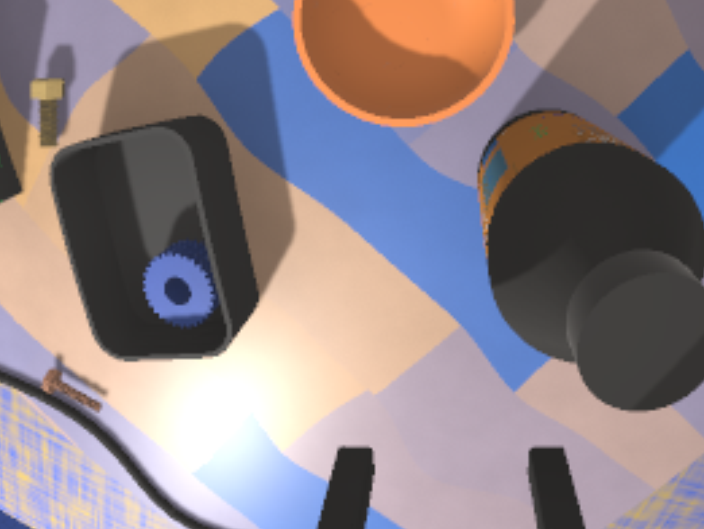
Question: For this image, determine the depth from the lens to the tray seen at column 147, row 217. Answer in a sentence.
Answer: Measured from the camera, the tray seen at column 147, row 217 is 27.6 cm away.

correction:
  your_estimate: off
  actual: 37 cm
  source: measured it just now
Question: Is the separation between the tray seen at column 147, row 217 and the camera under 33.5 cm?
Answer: No

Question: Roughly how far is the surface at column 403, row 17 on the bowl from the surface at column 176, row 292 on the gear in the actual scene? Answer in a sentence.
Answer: The straight-line distance between the surface at column 403, row 17 on the bowl and the surface at column 176, row 292 on the gear is 21 cm.

